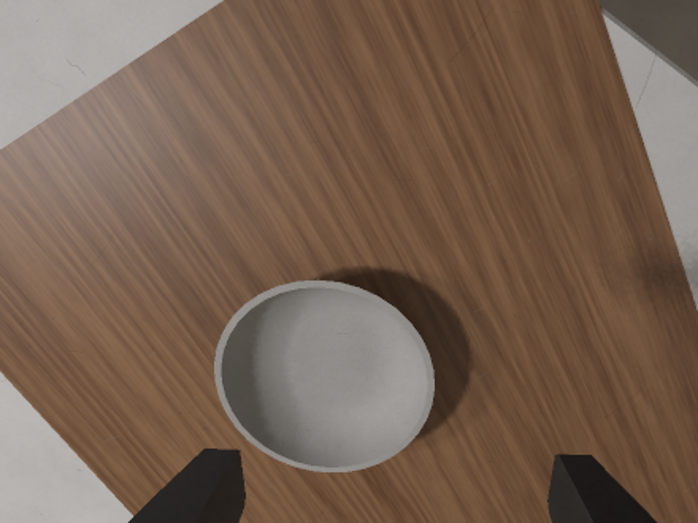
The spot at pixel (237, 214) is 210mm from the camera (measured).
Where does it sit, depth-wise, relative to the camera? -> The depth is 210mm.
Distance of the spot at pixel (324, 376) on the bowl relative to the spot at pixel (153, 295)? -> Straight line: 81mm.
